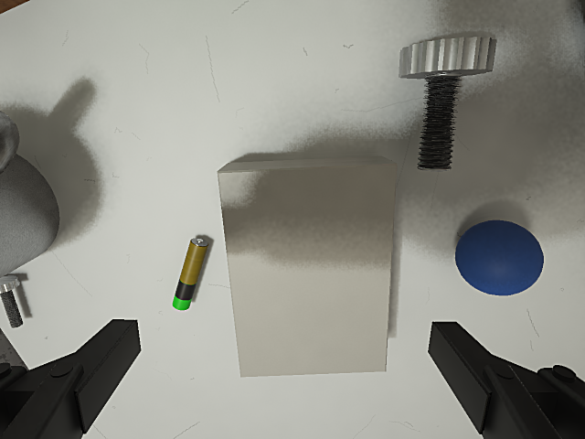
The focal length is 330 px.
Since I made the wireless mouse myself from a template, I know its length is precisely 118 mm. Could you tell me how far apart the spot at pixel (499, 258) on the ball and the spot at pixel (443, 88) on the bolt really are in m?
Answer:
0.084 metres.
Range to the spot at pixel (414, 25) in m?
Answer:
0.159 metres.
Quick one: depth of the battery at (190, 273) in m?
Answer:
0.188 metres.
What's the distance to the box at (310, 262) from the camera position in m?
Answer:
0.165 metres.
